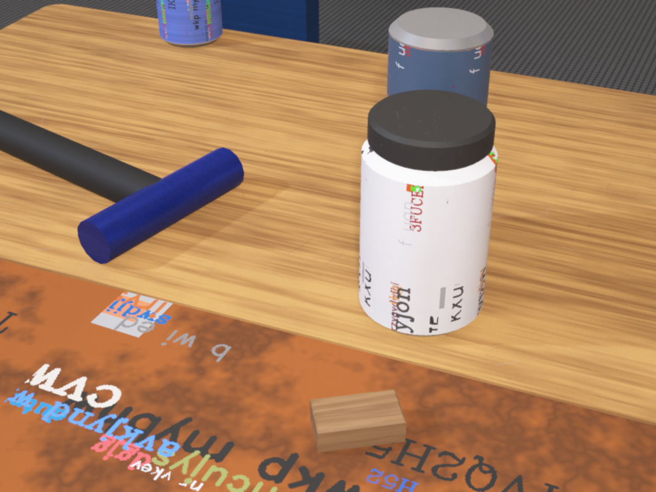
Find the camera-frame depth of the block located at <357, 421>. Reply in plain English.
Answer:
16.8 inches from the camera.
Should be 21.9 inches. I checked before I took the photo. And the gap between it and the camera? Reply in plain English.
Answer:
That's 21.9 inches.
